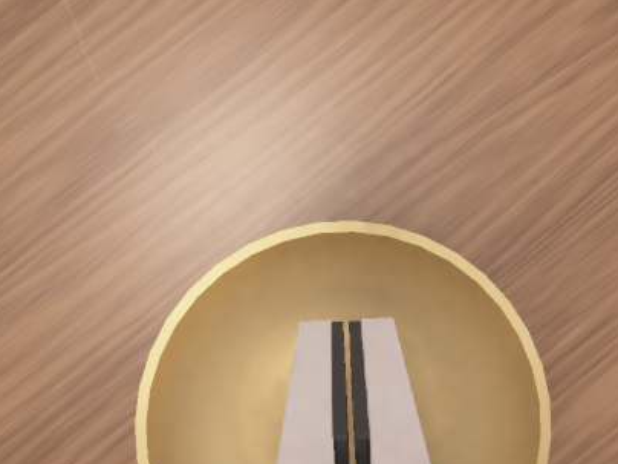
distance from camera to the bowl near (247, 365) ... 22.9 centimeters
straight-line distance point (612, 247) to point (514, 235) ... 3.2 centimeters
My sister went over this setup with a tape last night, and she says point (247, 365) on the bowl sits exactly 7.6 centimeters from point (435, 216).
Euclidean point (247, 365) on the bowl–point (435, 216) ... 7.6 centimeters
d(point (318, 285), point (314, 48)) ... 7.5 centimeters
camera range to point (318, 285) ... 22.4 centimeters
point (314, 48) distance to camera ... 23 centimeters
